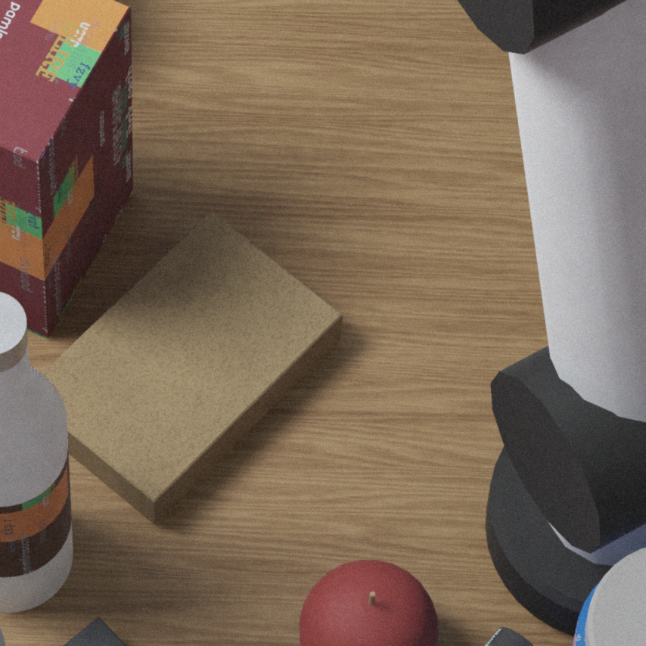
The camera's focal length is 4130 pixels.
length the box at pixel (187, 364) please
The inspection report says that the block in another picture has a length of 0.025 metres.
Roughly 0.14 metres
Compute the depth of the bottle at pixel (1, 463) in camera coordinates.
Roughly 1.78 metres
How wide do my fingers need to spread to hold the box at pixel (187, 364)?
Roughly 0.09 metres
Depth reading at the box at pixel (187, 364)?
Roughly 1.94 metres
